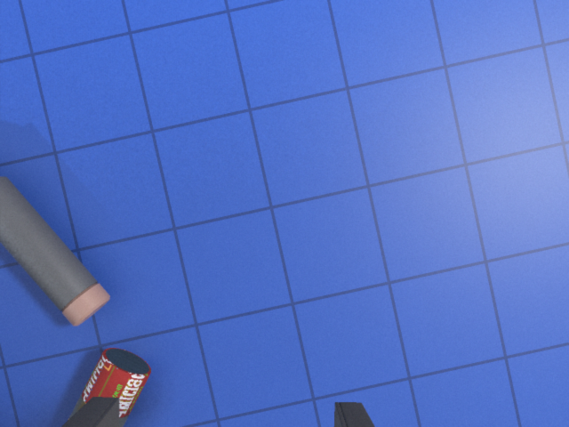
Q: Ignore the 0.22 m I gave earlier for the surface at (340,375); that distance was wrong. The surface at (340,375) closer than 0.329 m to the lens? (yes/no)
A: yes
